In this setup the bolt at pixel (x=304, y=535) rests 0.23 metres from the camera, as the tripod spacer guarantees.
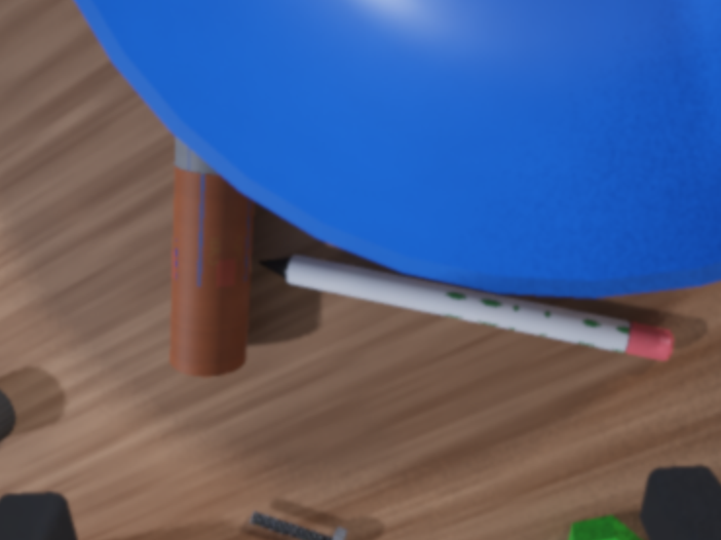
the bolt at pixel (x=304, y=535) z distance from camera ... 0.23 metres.
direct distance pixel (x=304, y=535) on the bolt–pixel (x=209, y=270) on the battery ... 0.09 metres.
